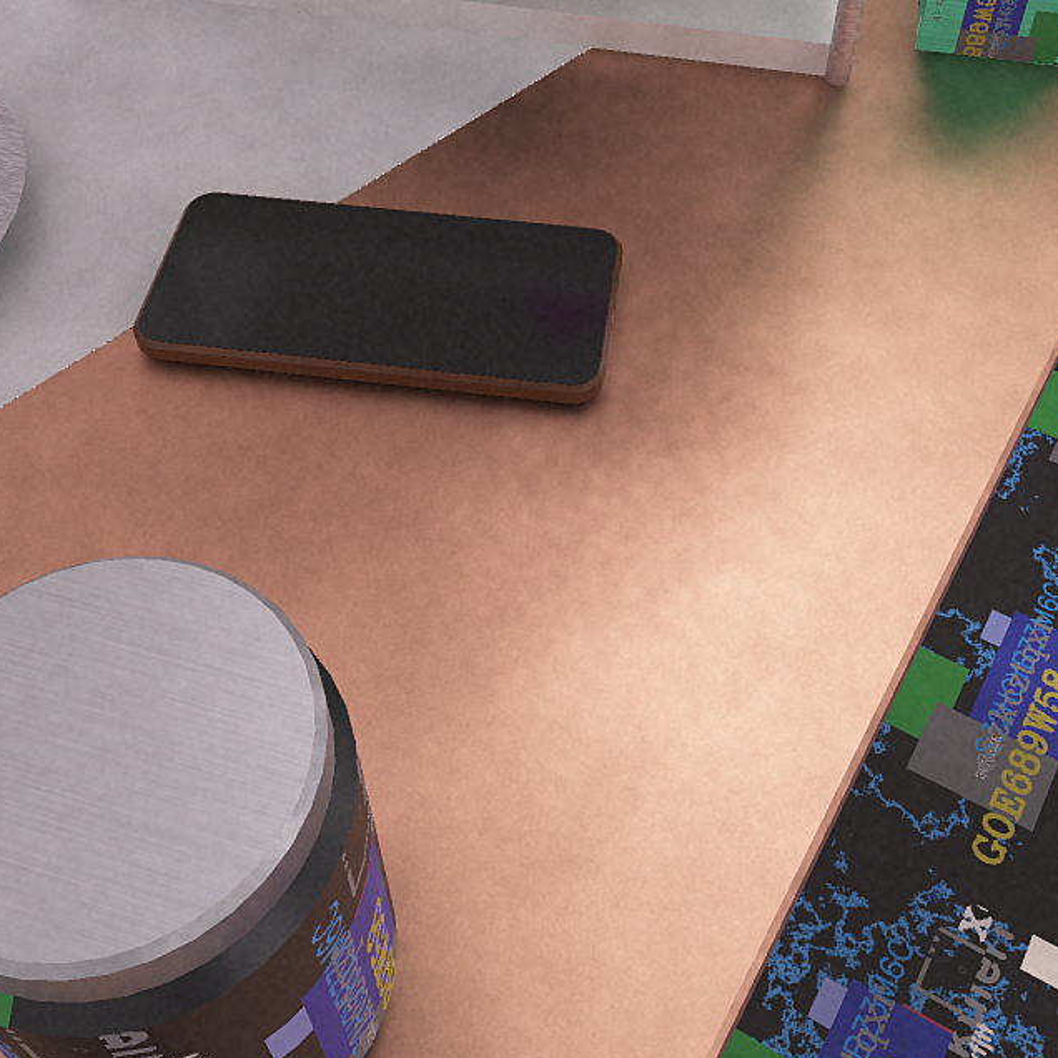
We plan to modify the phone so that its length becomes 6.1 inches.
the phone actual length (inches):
6
